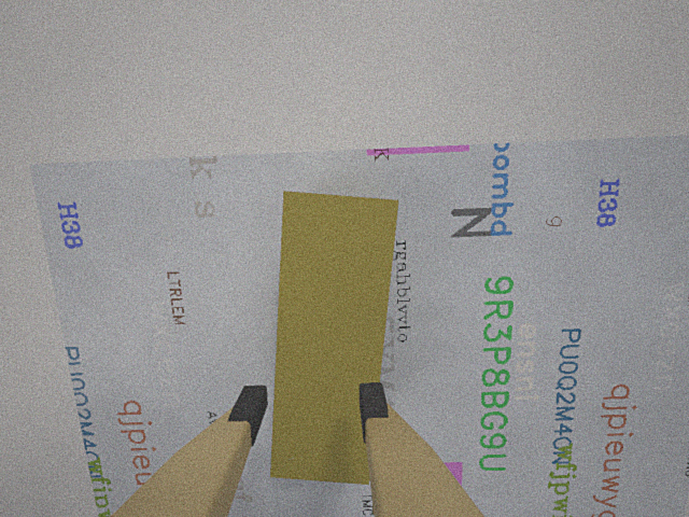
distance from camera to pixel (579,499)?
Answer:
24.1 centimeters
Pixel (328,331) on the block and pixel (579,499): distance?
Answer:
24.1 centimeters
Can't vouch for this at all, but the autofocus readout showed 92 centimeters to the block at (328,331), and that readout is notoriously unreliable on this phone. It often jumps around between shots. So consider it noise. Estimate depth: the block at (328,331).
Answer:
16 centimeters
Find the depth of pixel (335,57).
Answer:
19.4 centimeters
